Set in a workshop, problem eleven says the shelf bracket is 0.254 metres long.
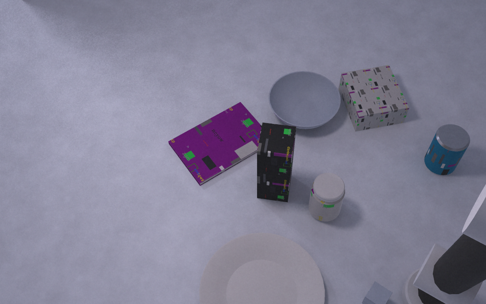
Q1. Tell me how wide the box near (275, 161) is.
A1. 0.073 metres

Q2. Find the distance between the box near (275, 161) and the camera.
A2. 1.103 metres

